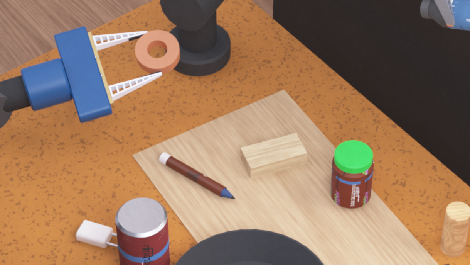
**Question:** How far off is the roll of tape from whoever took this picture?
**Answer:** 2.2 m

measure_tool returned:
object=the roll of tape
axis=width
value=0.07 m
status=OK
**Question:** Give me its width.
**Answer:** 0.07 m

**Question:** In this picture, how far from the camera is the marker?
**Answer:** 2.18 m

